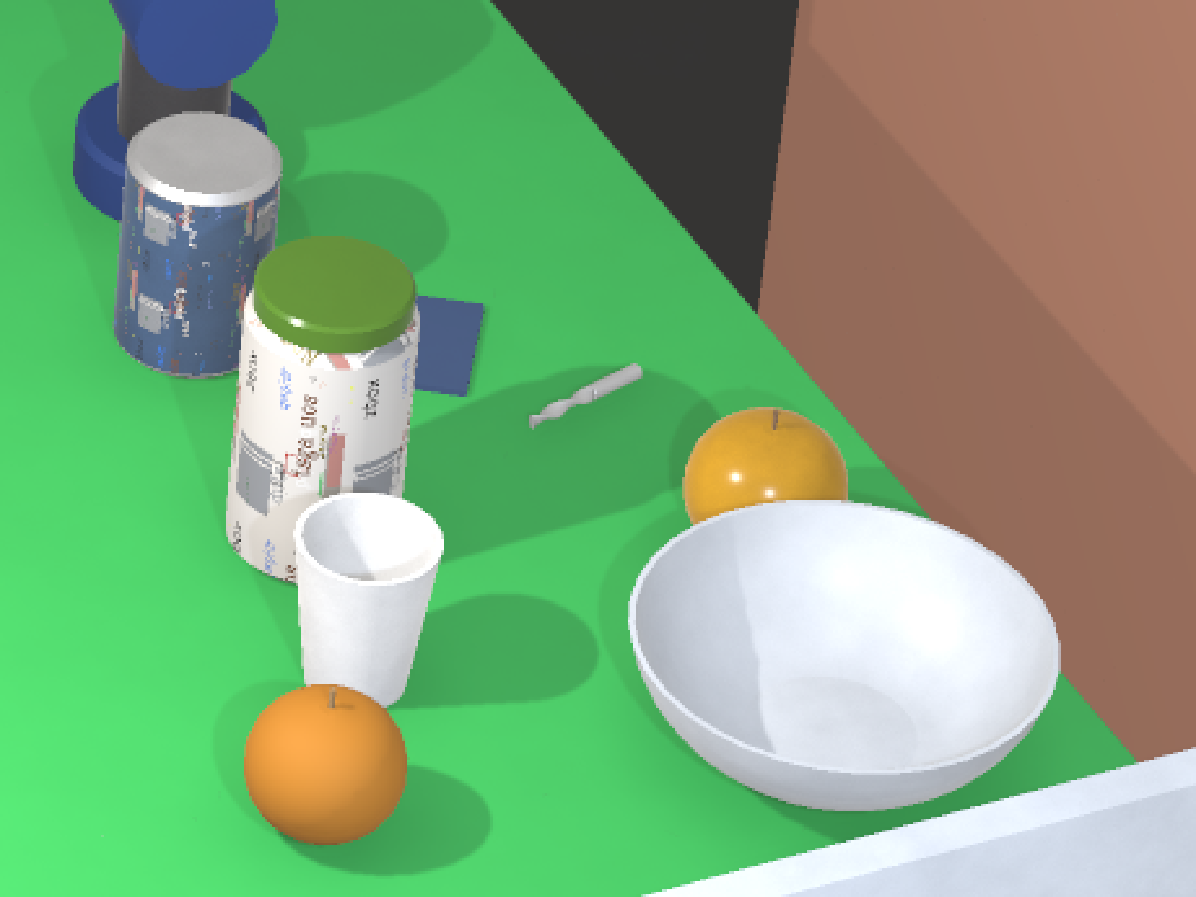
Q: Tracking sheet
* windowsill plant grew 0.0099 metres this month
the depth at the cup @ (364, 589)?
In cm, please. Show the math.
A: Actual span ≈ 5.9 cm
Edge pixels: (299, 577), (424, 610)
Apparent span = √((424 − 299)² + (610 − 577)²) = 129 px
Focal length ≈ 8490 px
Depth = focal length × actual span / apparent span = 8490 × 5.9 / 129 = 388.3 cm
